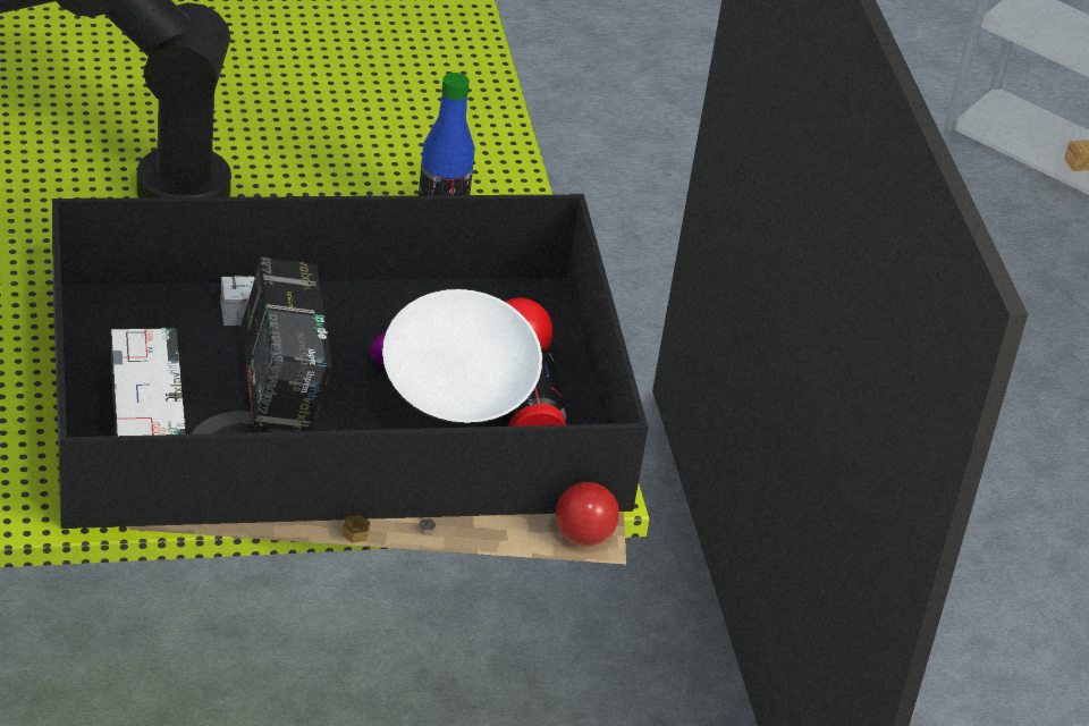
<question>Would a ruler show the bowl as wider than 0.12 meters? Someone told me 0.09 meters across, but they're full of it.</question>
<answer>yes</answer>
